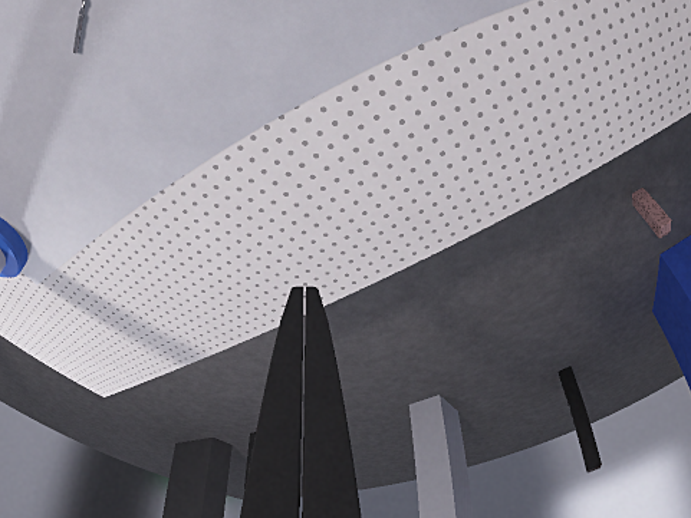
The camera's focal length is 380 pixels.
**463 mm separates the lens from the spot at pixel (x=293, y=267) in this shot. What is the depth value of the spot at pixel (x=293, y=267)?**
463 mm

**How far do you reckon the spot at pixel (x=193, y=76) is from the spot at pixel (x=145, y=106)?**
58 mm

